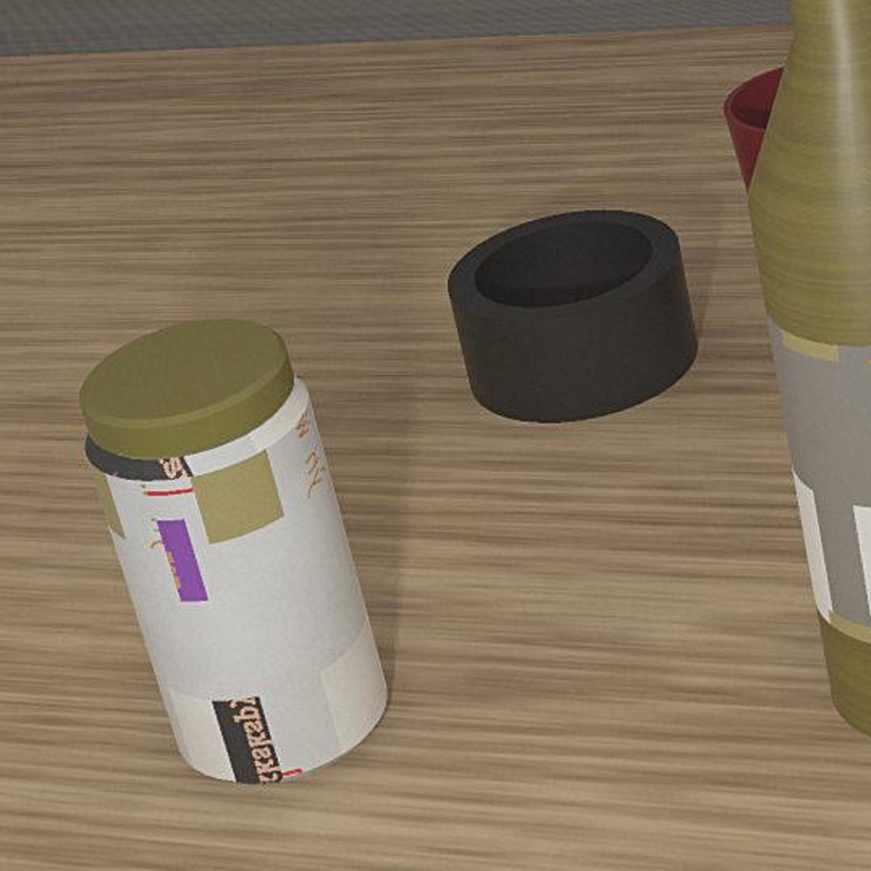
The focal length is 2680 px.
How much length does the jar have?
15.8 cm.

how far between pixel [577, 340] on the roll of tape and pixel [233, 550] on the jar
25.2 cm.

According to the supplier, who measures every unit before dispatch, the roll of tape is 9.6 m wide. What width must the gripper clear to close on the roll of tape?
Roughly 9.6 cm. The 9.6 m figure must have the wrong number or unit.

